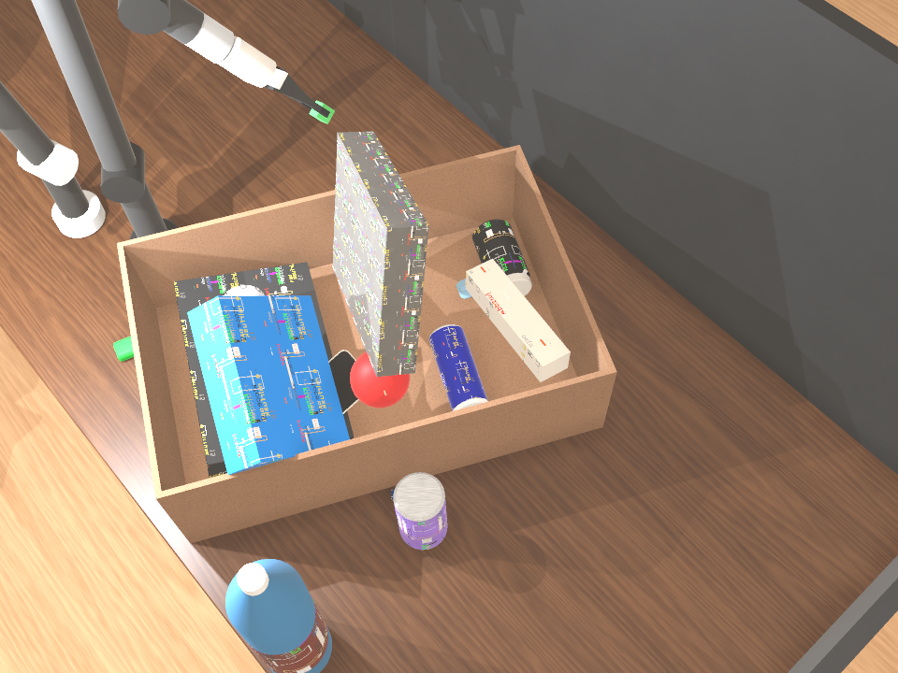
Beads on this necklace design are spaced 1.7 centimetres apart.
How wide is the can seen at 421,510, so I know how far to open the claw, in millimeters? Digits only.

64

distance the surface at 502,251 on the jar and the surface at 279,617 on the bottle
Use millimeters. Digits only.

676

